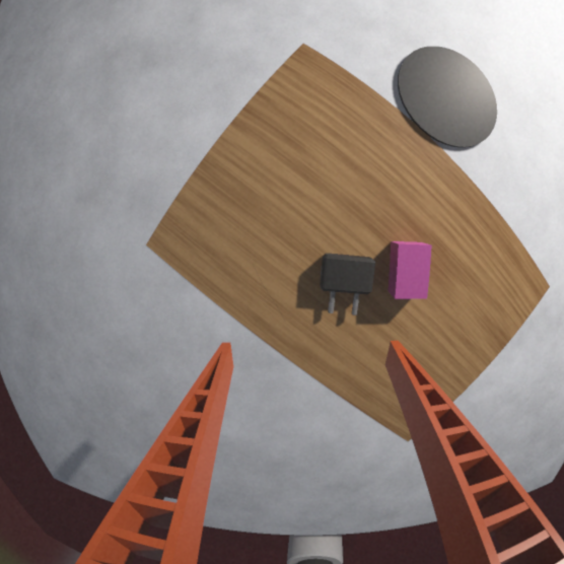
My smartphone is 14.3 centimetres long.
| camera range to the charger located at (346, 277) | 21.6 centimetres. |
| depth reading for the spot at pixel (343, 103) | 20 centimetres. |
